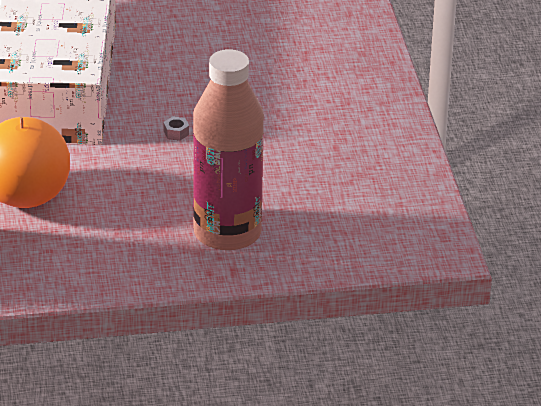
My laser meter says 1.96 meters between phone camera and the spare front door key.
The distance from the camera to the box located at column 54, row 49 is 2 meters.
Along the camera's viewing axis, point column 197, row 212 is 1.88 meters out.
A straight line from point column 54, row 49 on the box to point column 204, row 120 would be 0.23 meters long.
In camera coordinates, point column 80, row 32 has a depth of 2.02 meters.
